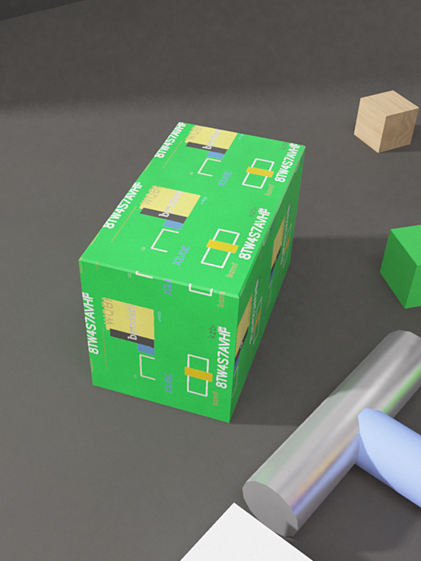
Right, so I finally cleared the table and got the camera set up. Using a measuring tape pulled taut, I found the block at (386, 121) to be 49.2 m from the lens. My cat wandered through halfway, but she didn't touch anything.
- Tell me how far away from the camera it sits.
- It looks closer to 49.2 centimetres, so I'd double-check that 49.2 m.
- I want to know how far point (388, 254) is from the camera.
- 39.6 centimetres
